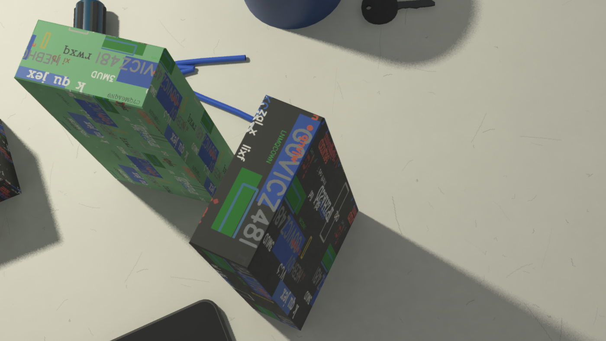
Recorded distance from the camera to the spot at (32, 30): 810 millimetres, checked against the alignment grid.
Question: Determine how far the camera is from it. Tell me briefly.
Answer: Measured from the camera, the spot at (32, 30) is 810 millimetres away.

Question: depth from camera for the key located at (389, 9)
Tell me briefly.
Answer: The key located at (389, 9) is at a depth of 763 millimetres.

